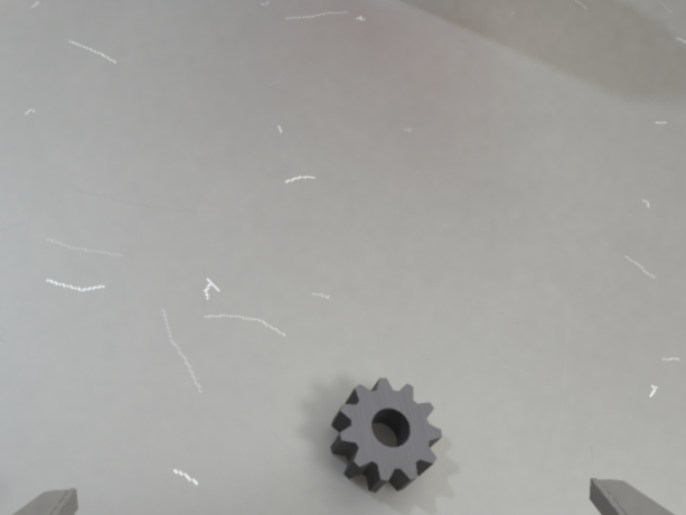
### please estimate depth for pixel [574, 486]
7.2 inches

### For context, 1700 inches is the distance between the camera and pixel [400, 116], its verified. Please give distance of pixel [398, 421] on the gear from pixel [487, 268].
2.7 inches

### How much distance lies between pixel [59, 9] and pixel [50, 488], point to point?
6.8 inches

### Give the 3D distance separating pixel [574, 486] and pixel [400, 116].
5.5 inches

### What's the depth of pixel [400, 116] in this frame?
I think there's been a mix-up: it looks like 9.9 inches, not 1700 inches.

